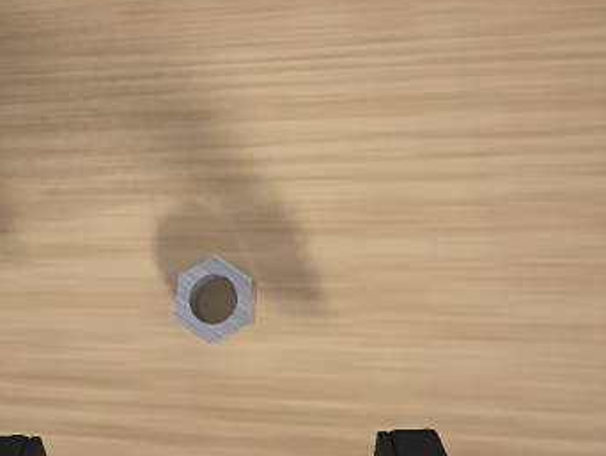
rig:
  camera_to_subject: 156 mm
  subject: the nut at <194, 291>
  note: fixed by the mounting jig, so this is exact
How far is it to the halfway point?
78 mm

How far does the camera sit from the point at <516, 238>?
162 mm

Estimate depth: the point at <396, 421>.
153 mm

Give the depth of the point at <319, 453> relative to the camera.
153 mm

